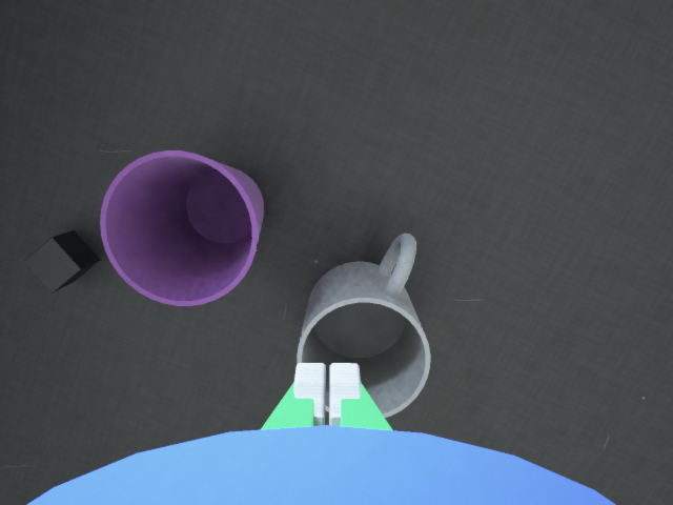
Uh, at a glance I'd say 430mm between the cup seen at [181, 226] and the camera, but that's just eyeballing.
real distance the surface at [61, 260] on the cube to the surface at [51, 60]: 141mm
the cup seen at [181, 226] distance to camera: 343mm
